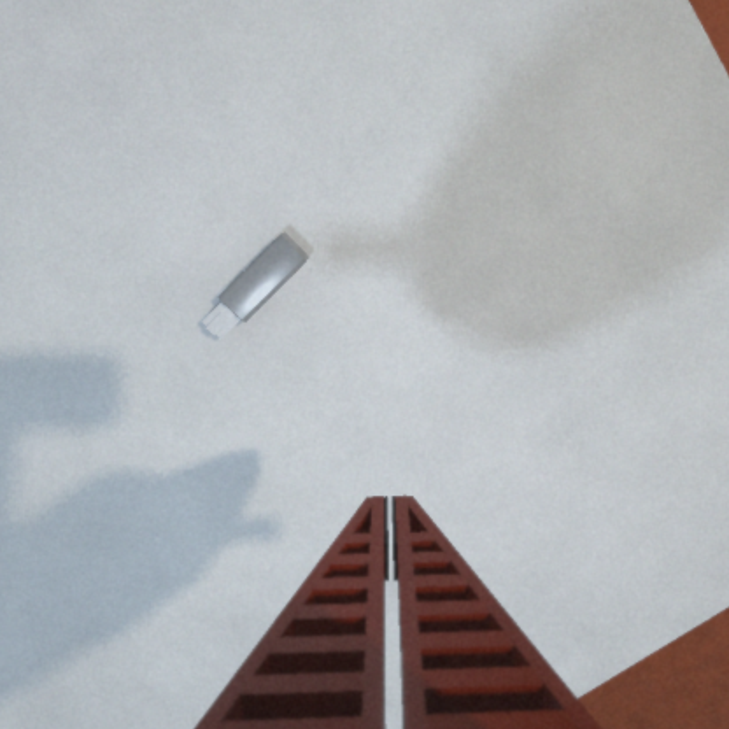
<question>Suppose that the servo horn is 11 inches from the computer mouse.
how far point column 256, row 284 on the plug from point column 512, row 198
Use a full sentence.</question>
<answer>A string stretched from point column 256, row 284 on the plug to point column 512, row 198 would measure 4.9 inches.</answer>
